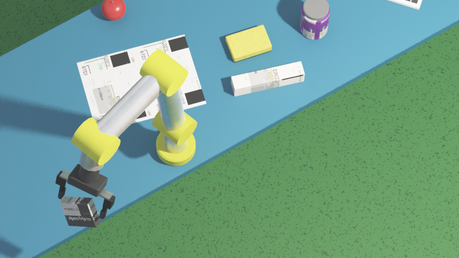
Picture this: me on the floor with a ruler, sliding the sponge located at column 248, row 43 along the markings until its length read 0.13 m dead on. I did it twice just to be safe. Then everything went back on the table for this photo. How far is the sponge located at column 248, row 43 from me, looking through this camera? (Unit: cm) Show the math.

Actual size ≈ 13.0 cm (given)
Endpoints: (229, 49), (268, 37)
Size in the image = √((268 − 229)² + (49 − 37)²) = 41 px
Focal length ≈ 1830 px
Distance = focal length × actual size ÷ size in the image = 1830 × 13.0 ÷ 41 = 580.2 cm
